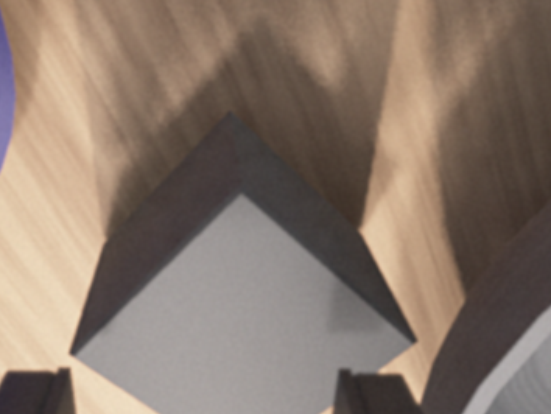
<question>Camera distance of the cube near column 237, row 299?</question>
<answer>Around 9 cm.</answer>
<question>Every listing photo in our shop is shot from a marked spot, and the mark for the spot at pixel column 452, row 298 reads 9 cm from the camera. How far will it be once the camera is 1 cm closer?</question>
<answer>8 cm.</answer>
